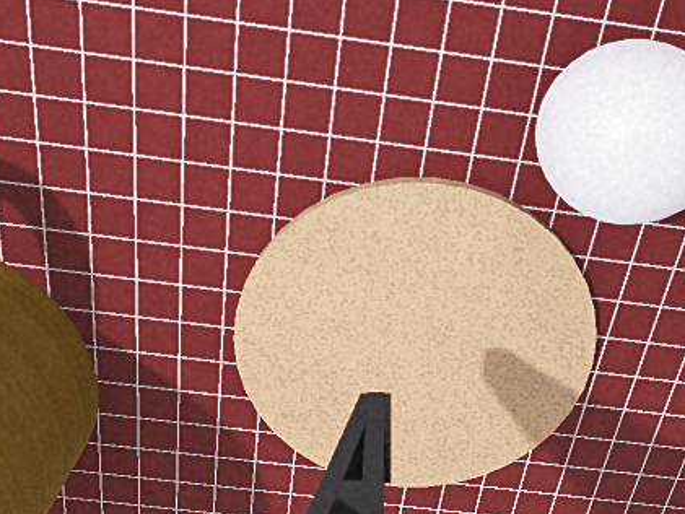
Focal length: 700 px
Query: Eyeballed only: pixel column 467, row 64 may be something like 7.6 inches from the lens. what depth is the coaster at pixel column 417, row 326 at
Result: roughly 7.2 inches
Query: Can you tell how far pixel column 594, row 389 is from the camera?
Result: roughly 7.6 inches
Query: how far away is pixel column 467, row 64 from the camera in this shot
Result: roughly 6.1 inches
